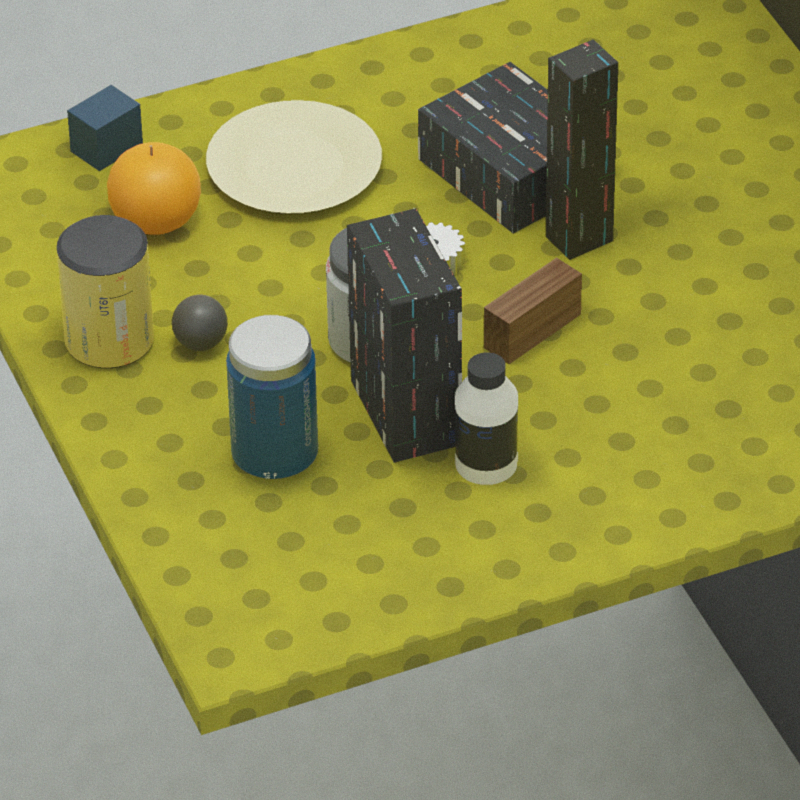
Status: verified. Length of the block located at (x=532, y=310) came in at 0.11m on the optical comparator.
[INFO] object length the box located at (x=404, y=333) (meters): 0.22
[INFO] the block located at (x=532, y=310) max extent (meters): 0.11
